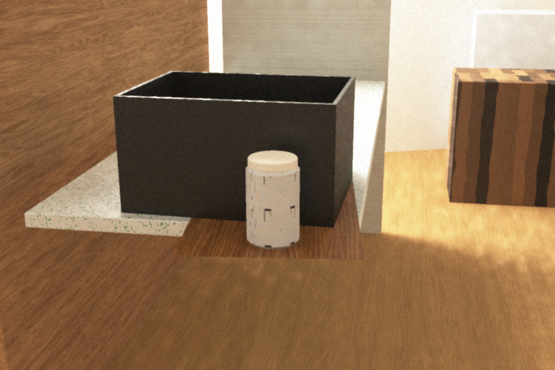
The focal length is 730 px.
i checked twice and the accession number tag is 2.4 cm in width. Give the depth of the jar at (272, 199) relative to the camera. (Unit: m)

1.156 metres

